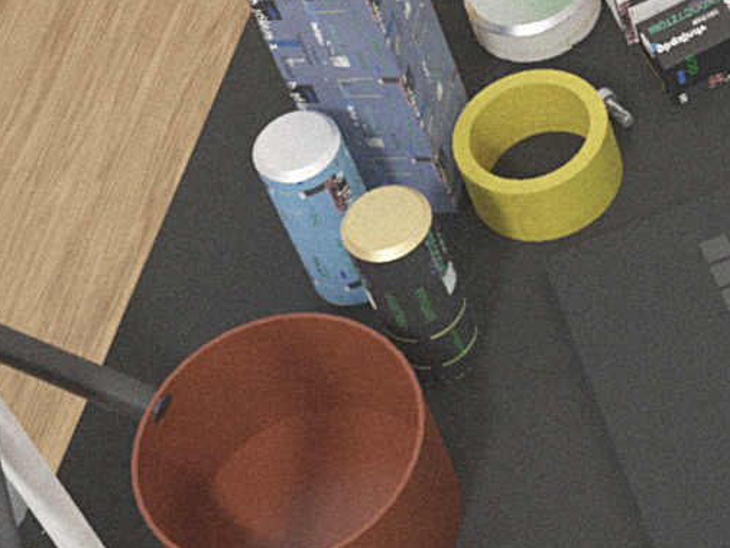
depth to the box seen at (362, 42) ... 1.52 meters.
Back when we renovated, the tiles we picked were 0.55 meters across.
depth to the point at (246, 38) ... 1.79 meters.
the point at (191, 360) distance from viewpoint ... 1.51 meters.
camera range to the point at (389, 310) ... 1.51 meters.
